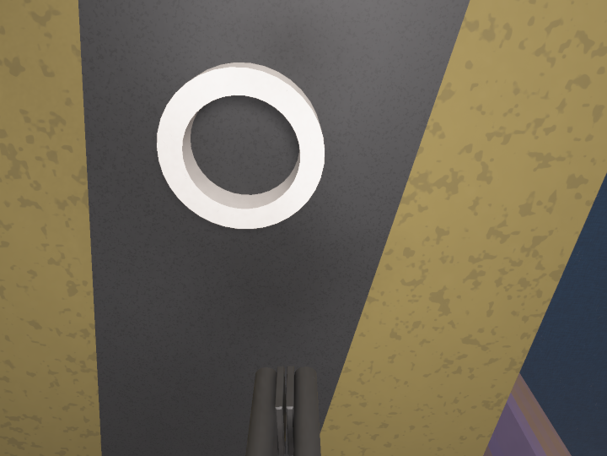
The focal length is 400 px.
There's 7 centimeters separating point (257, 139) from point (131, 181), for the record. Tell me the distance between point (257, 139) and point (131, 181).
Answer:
It comes to 7 centimeters.
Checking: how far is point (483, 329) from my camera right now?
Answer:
That's 26.6 centimeters.
